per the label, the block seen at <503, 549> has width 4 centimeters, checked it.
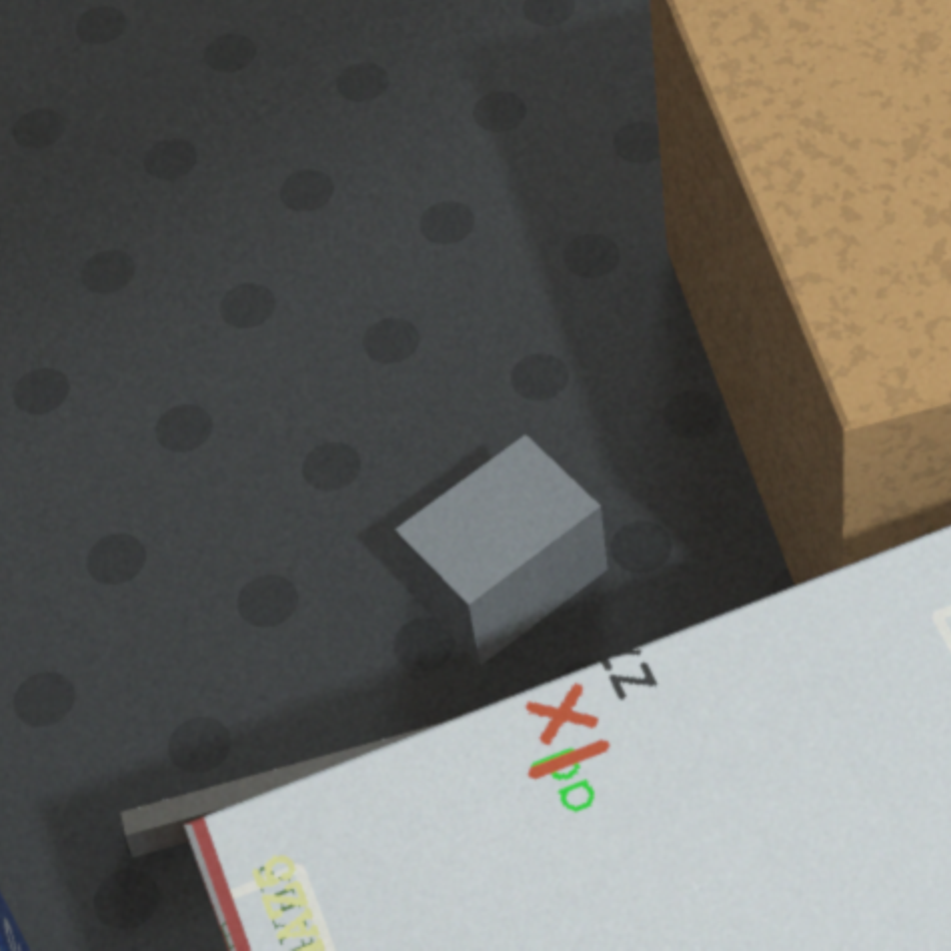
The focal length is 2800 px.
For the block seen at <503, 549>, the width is 4 centimeters.
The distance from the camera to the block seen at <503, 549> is 57 centimeters.
